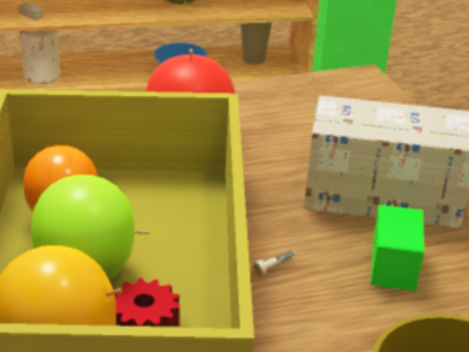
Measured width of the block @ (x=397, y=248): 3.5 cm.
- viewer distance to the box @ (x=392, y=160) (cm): 71.4
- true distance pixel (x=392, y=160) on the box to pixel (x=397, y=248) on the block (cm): 9.2
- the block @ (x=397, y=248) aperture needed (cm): 3.5
